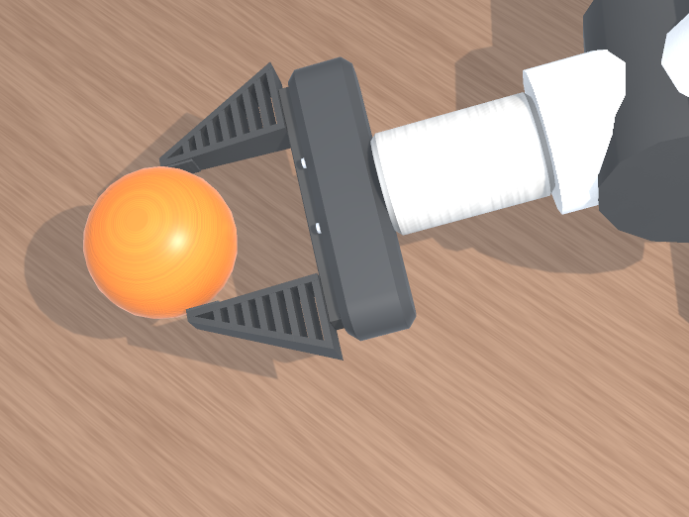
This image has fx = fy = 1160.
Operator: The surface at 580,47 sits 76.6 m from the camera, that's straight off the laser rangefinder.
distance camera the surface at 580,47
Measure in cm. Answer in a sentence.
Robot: About 76.6 cm, going by the photo. Is 76.6 m a typo?
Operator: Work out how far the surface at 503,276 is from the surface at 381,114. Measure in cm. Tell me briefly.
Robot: Just about 13.6 cm.
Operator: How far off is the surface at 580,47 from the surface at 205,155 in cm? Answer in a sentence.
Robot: It comes to 31.2 cm.
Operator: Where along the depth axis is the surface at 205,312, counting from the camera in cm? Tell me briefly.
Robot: 54.4 cm from the camera.
